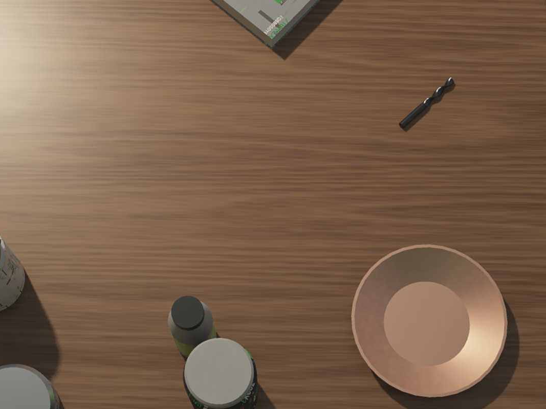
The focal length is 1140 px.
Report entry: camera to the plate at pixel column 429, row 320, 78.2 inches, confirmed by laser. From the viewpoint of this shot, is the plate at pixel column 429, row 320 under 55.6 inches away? No
